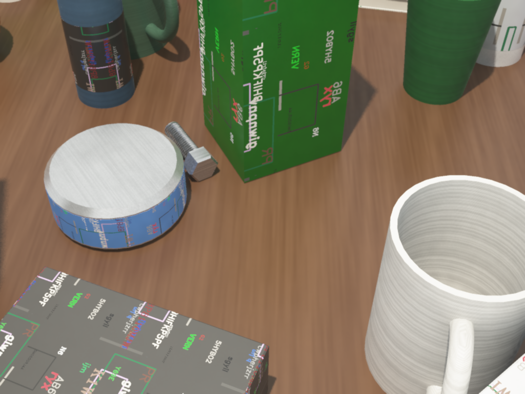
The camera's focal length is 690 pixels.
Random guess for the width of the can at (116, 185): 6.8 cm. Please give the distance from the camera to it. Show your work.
Real size ≈ 8.1 cm
Edge pixels: (49, 200), (184, 171)
Size in pixels = √((184 - 49)² + (200 - 171)²) = 138 px
Distance from the camera = focal length · real size / size in pixels = 690 · 8.1 / 138 = 40.5 cm
